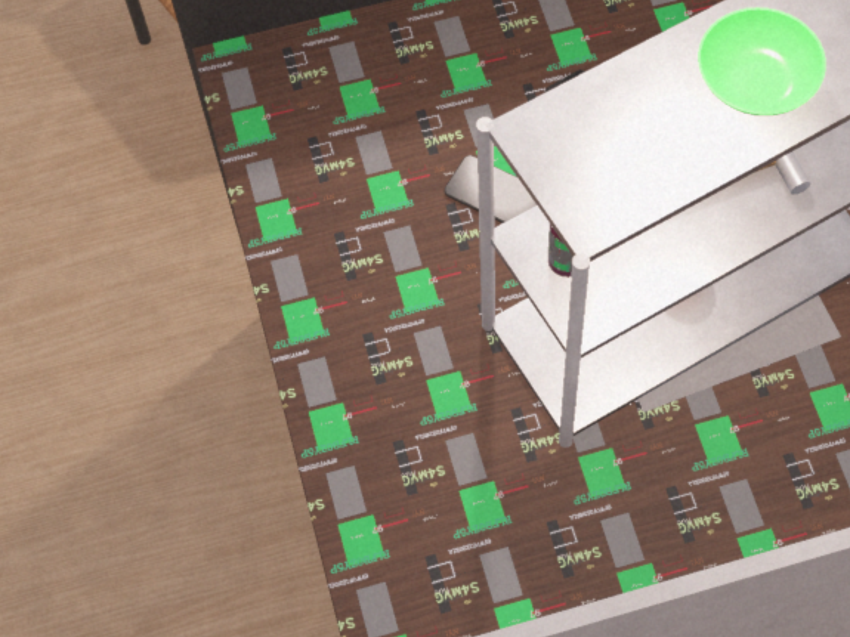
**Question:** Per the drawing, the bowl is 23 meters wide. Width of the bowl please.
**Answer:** I think there's been a mix-up: it looks like 0.14 meters, not 23 meters.

